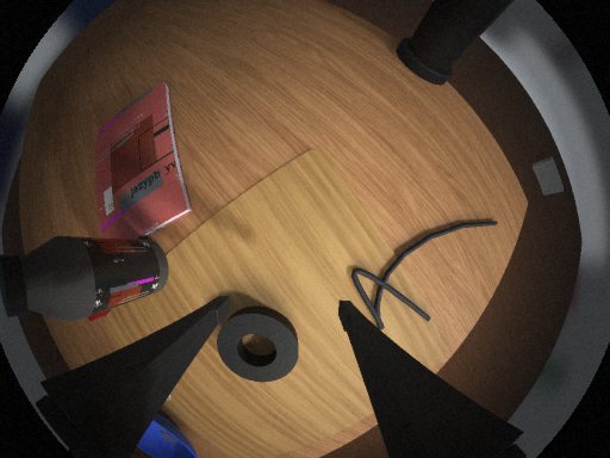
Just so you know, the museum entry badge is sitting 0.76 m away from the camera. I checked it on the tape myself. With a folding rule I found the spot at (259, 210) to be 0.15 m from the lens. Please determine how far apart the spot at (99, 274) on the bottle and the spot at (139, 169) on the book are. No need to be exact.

It comes to 0.11 m.

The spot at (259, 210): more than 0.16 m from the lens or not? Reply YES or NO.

NO

